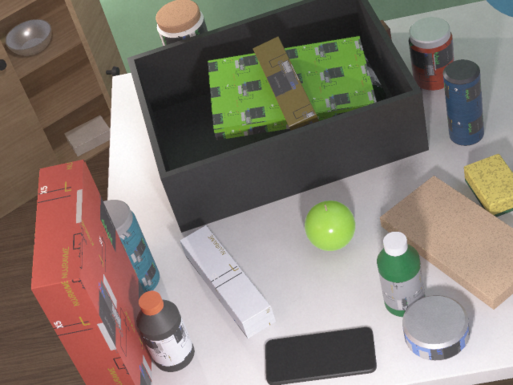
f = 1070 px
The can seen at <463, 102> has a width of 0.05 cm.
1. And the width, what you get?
About 0.05 meters, going by the photo. Is 0.05 cm a typo?
